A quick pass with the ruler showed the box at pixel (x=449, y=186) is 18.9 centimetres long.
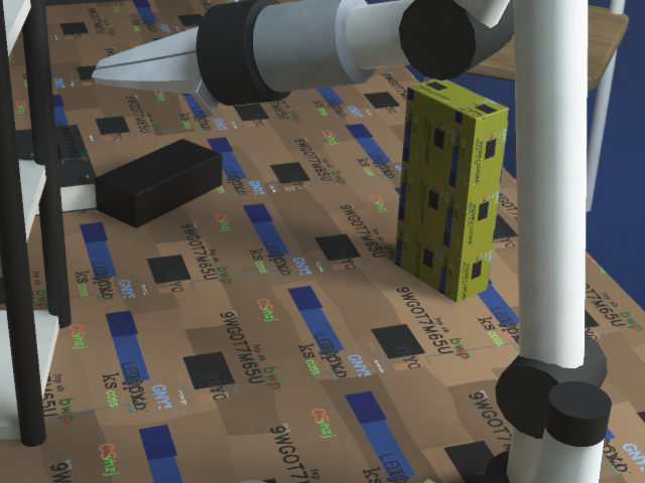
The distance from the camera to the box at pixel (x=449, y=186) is 105 centimetres.
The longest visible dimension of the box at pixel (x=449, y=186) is 18.9 centimetres.
